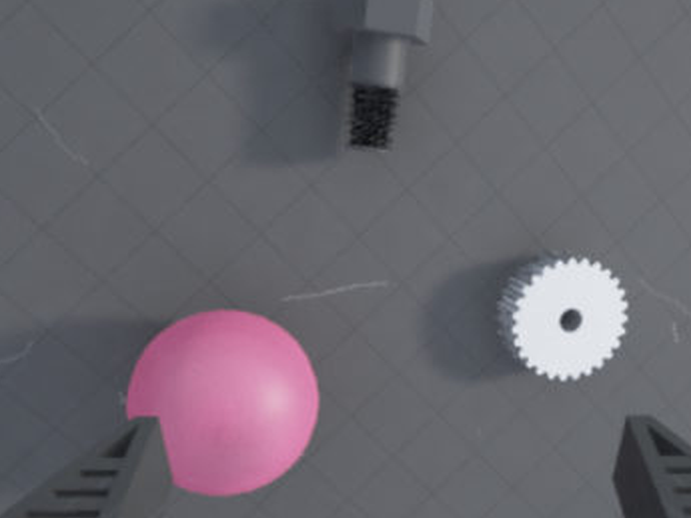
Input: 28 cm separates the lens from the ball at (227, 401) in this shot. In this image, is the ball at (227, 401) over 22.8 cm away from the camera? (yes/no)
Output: yes
